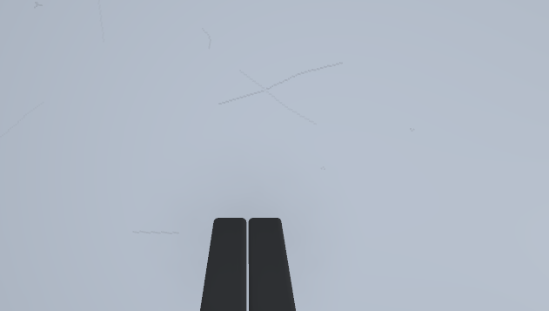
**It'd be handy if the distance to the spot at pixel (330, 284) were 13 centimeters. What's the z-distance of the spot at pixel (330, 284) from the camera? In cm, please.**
In camera coordinates, the spot at pixel (330, 284) has a depth of 17.9 centimeters.

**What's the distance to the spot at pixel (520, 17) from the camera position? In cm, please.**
The scene depth at the spot at pixel (520, 17) is 18.6 centimeters.

